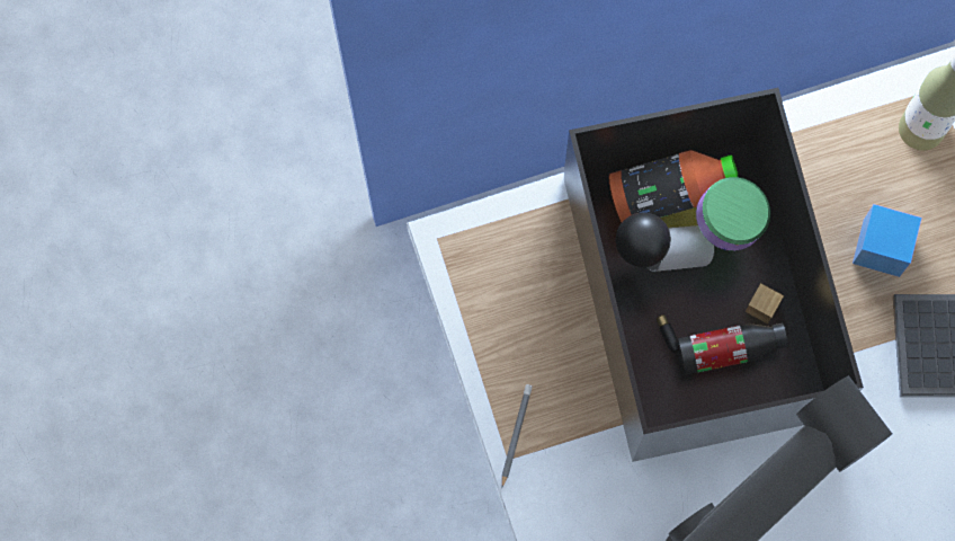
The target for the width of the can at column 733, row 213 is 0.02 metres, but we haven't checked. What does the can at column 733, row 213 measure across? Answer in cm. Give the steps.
Depth ≈ 213.9 cm
Edge pixels: (707, 239), (758, 188)
Apparent size = √((758 - 707)² + (239 - 188)²) = 72 px
Focal length ≈ 1770 px
Physical size = depth · apparent size / focal length = 213.9 · 72 / 1770 = 8.7 cm
